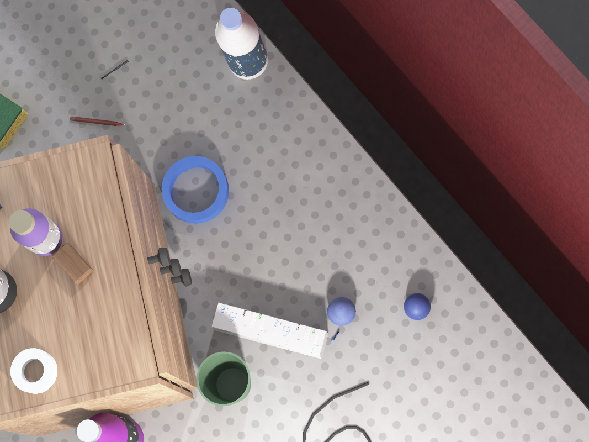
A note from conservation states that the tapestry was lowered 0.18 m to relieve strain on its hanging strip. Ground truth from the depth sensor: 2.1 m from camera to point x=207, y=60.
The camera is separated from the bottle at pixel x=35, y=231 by 1.71 m.
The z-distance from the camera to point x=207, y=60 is 2.1 m.
